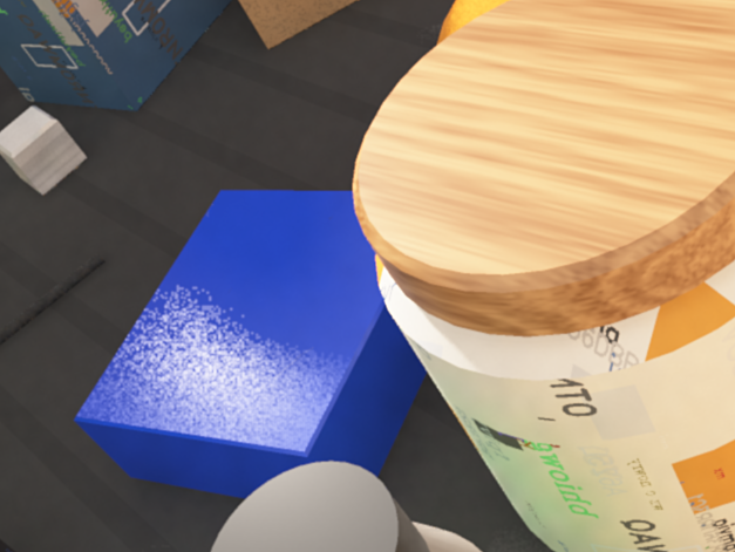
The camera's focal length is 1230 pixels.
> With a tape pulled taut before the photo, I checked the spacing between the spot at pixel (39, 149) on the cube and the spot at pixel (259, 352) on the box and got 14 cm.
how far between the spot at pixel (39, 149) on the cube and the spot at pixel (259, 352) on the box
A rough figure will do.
14 cm
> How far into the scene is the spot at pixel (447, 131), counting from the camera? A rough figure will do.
17 cm
